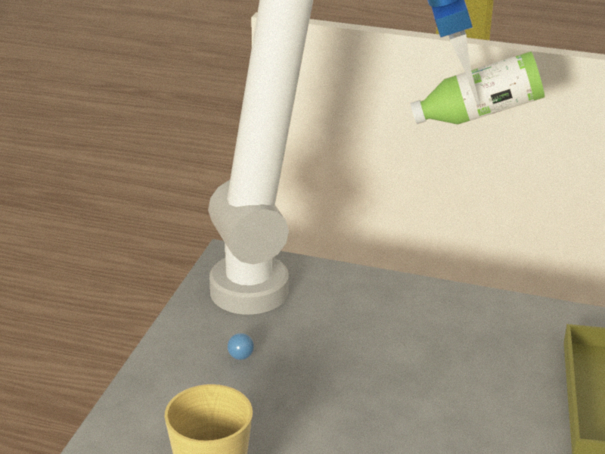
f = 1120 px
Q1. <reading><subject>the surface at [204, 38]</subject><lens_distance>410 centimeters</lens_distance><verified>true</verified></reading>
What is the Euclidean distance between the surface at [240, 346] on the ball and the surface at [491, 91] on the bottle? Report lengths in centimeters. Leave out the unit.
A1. 46

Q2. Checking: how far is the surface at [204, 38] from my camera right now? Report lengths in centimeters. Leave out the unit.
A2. 410

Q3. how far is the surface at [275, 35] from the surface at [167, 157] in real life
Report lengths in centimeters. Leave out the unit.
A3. 205

